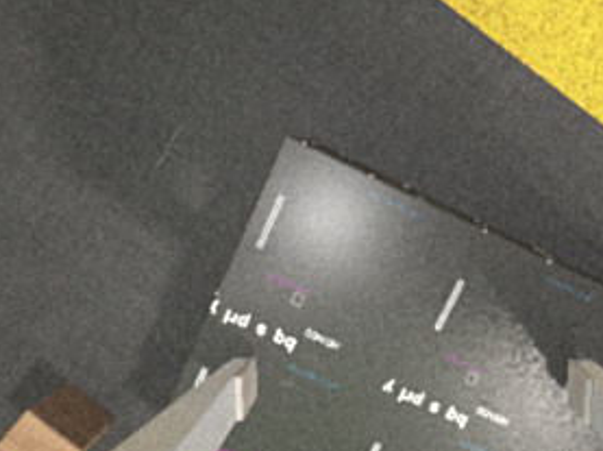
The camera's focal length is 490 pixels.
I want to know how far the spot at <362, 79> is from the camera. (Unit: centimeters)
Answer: About 19.2 centimetres.
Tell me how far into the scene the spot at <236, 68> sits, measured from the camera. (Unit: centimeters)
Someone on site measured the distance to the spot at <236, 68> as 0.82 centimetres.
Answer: I think there's been a mix-up: it looks like 20.1 centimetres, not 0.82 centimetres.
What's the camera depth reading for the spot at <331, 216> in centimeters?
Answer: About 14.7 centimetres.
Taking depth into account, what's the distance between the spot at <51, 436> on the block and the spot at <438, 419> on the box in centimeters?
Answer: About 14.9 centimetres.
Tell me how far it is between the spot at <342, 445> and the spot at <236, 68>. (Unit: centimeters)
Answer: About 14.4 centimetres.
